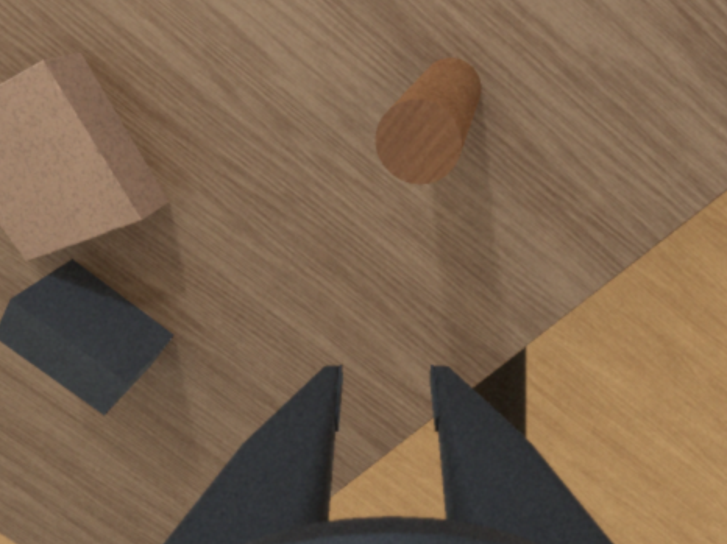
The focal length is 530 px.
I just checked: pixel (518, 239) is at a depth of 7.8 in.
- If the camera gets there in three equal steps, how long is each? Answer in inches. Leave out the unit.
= 2.6
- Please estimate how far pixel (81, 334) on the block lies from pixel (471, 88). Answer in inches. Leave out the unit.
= 7.8
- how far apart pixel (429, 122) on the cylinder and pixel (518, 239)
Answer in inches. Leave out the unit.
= 3.6
